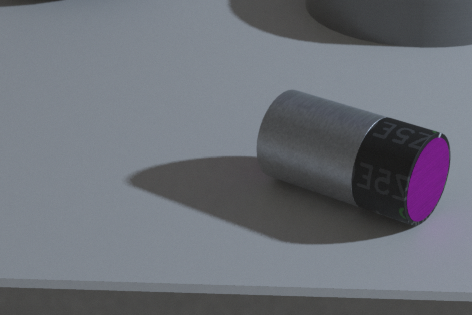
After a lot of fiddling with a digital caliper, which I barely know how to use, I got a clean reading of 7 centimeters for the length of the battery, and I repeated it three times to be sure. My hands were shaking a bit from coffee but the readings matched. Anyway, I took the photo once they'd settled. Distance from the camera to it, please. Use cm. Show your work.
Actual size ≈ 7.0 cm (your figure)
Endpoints: (261, 123), (445, 185)
Apparent size = √((445 − 261)² + (185 − 123)²) = 194 px
Focal length ≈ 1130 px
Depth = focal length × actual size ÷ apparent size = 1130 × 7.0 ÷ 194 = 40.8 cm
